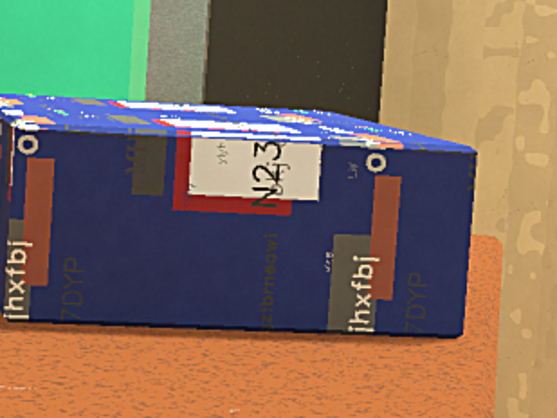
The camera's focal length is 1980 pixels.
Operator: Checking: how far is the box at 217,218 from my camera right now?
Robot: About 28.3 cm
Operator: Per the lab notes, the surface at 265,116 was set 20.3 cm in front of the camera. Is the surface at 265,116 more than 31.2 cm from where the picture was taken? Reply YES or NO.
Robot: NO
